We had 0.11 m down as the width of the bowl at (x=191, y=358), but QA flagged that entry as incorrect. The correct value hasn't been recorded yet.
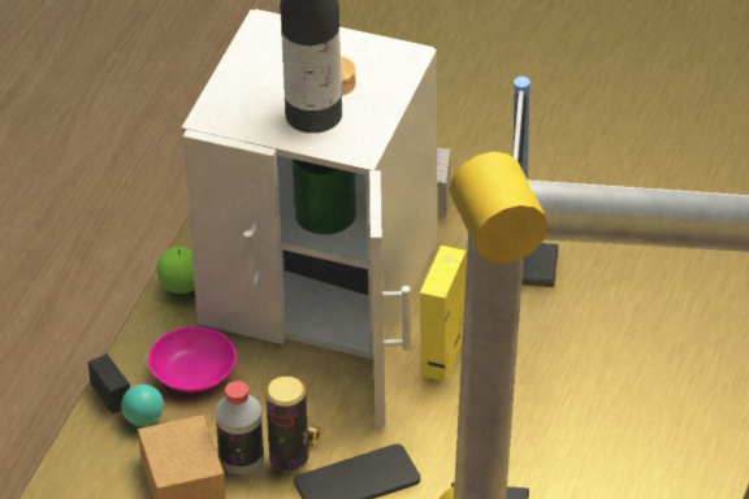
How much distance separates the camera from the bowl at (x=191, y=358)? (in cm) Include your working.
Physical size ≈ 11.7 cm
Endpoints: (148, 358), (234, 358)
Size in pixels = 234 − 148 = 86 px
Focal length ≈ 3300 px
Distance from the camera = focal length × physical size ÷ size in pixels = 3300 × 11.7 ÷ 86 = 449.0 cm
